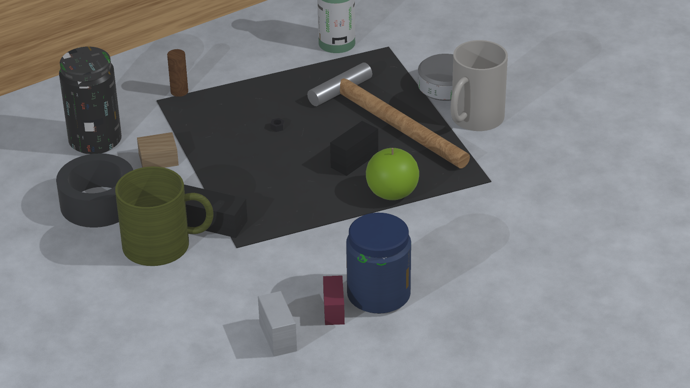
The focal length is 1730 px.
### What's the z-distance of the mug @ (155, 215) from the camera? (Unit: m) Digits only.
2.3

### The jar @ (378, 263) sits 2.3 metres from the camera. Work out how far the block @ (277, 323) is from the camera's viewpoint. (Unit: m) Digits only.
2.3

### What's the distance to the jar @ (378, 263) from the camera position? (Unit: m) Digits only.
2.3

